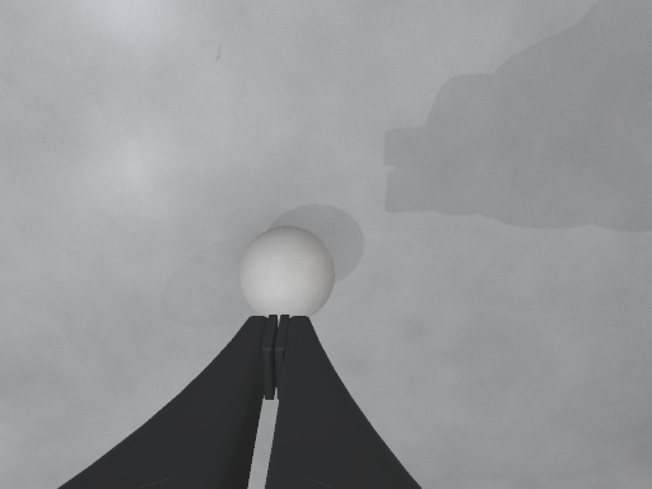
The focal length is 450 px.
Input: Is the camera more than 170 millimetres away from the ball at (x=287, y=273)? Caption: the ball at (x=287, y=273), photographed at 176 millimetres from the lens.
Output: yep
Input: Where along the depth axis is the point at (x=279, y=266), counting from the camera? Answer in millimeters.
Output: The depth is 176 millimetres.
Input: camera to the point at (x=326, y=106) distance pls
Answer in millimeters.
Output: That's 191 millimetres.
